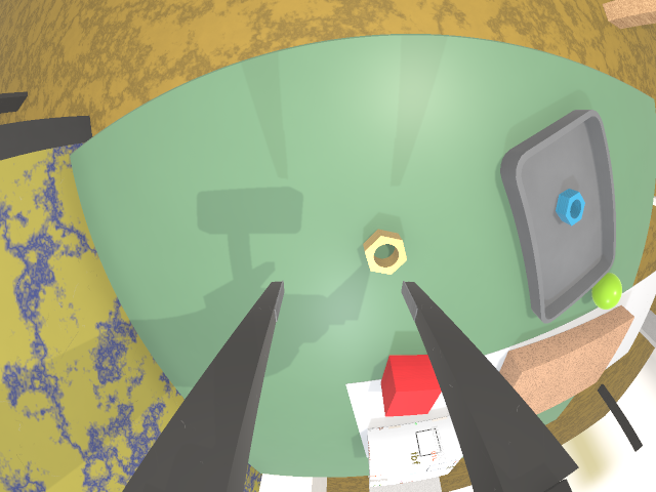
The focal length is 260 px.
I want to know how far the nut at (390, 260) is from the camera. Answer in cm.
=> 17.4
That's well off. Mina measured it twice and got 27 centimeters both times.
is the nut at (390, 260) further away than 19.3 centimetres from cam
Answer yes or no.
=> yes
